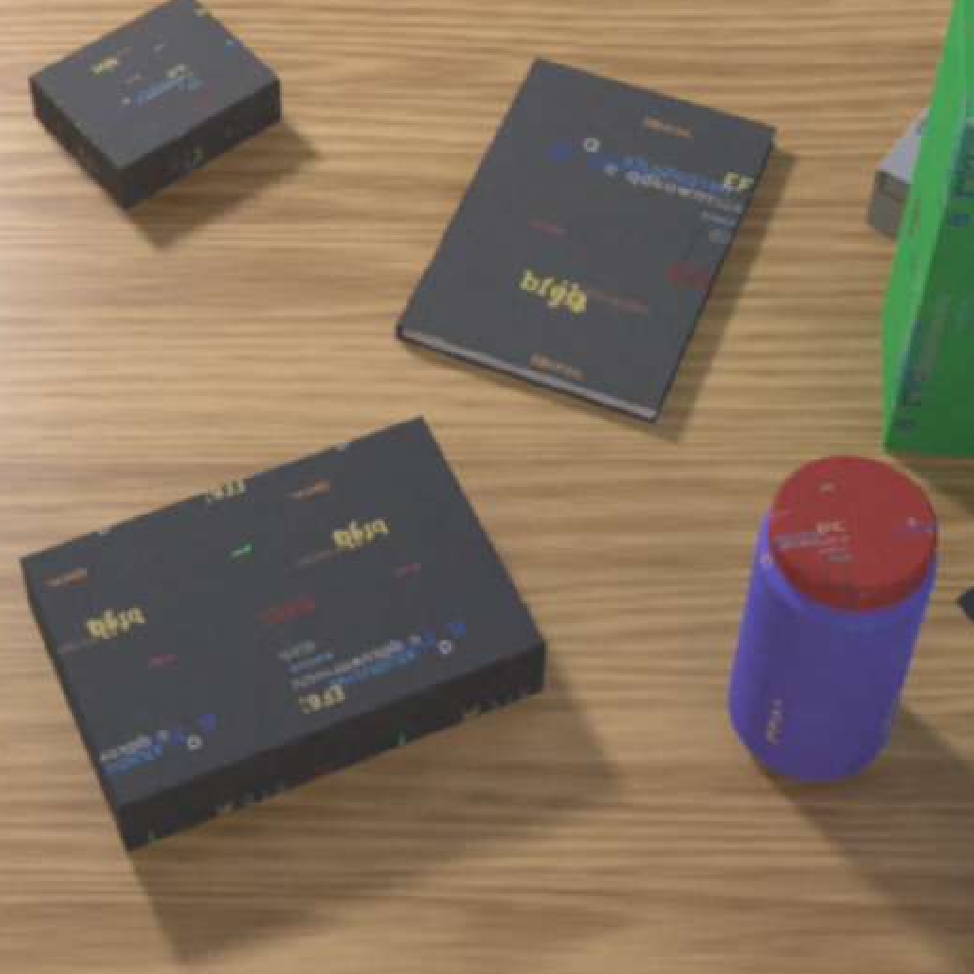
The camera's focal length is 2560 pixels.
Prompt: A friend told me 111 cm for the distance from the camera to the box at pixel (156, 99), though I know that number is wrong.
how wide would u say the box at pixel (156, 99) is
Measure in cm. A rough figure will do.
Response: 9 cm

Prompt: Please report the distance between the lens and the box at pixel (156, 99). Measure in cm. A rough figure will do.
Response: 115 cm

